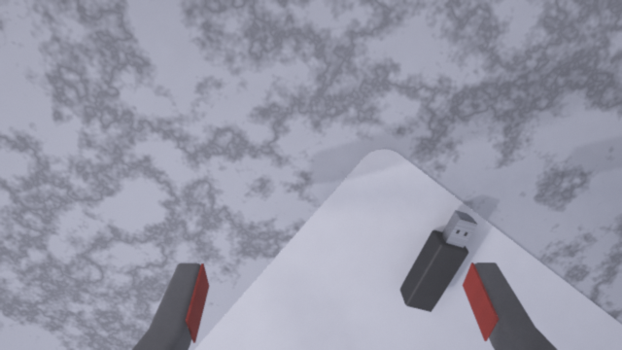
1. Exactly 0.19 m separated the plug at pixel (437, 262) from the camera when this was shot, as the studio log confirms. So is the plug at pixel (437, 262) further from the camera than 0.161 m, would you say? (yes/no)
Yes.
